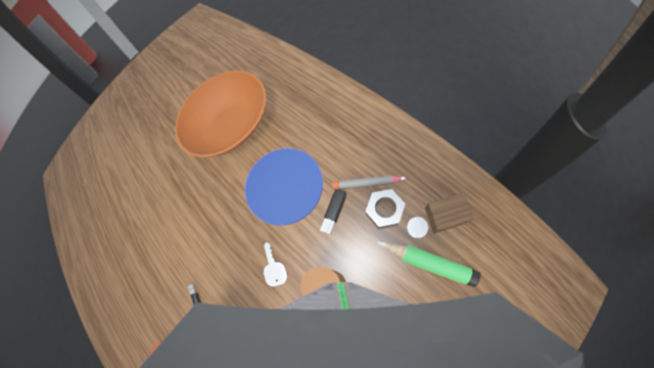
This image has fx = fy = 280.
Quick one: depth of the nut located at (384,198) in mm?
312 millimeters

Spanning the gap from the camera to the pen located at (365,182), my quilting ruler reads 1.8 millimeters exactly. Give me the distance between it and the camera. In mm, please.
About 325 millimeters, going by the photo. Is 1.8 millimeters a typo?

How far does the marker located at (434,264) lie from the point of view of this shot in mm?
273 millimeters

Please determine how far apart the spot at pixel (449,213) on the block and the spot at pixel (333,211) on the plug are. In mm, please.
130 millimeters

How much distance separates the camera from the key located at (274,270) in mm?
310 millimeters

